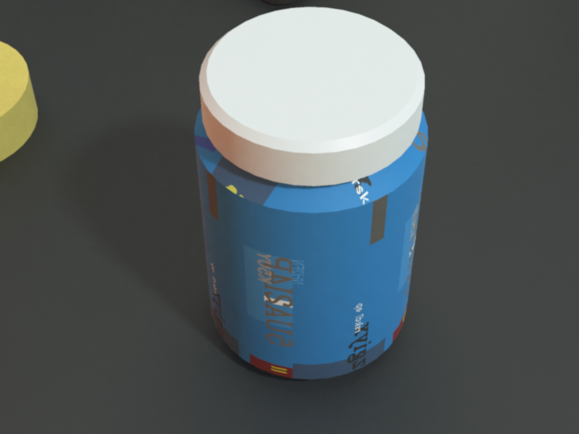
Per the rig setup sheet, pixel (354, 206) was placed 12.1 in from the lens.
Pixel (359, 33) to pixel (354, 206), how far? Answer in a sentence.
In the real scene, pixel (359, 33) and pixel (354, 206) are separated by 2.3 in, point to point.
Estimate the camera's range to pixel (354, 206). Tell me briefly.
The scene depth at pixel (354, 206) is 12.1 in.
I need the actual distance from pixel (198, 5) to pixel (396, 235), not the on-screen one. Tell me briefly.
Pixel (198, 5) and pixel (396, 235) are 9.8 in apart.
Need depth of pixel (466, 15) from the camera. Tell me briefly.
The range from the camera to pixel (466, 15) is 20.8 in.
